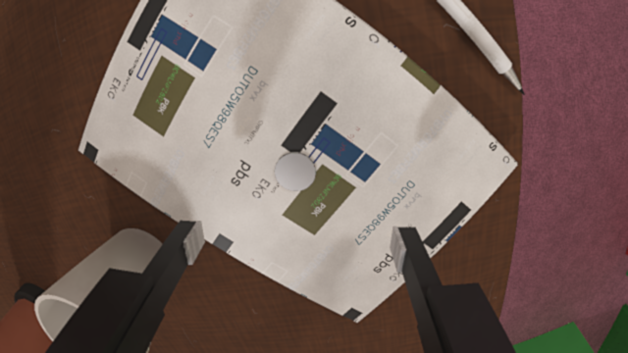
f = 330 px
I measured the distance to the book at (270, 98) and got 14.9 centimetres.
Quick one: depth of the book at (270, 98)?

14.9 centimetres

